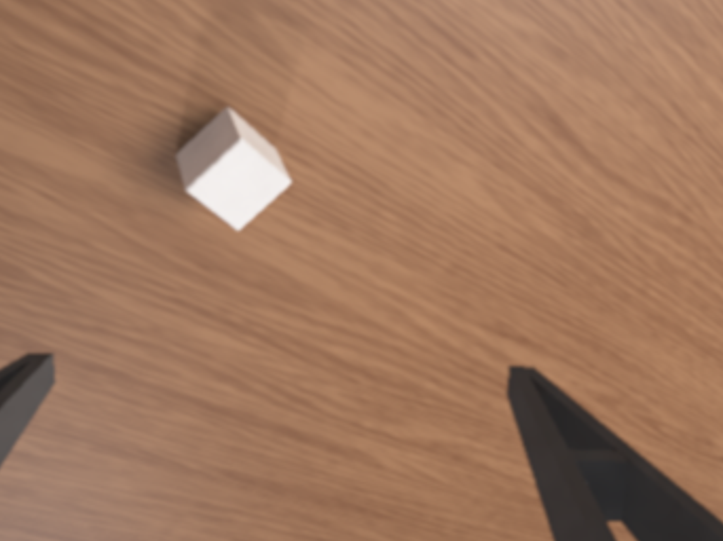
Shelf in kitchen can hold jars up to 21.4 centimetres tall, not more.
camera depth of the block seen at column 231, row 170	29.4 centimetres
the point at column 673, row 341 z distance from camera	49.1 centimetres
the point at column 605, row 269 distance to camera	43.5 centimetres
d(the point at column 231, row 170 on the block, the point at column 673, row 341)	31.4 centimetres
